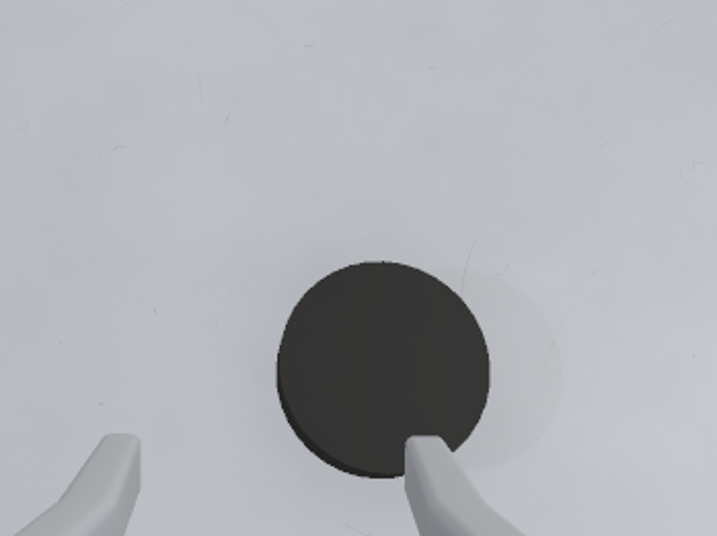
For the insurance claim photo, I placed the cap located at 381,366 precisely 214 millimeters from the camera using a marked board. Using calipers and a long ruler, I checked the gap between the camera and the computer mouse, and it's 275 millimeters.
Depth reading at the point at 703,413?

Roughly 239 millimeters.

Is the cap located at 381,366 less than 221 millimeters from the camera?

Yes.

